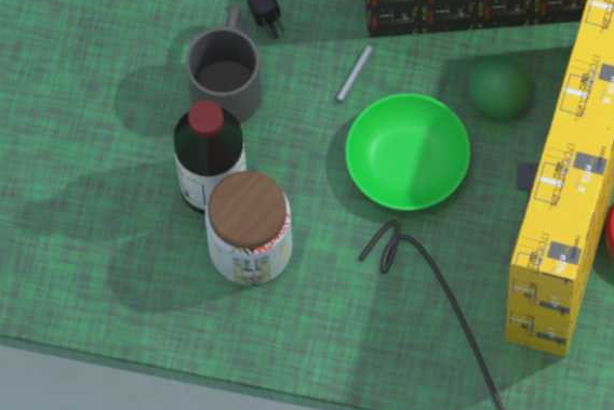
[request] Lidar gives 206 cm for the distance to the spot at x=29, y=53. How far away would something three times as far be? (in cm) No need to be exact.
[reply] 618 cm.
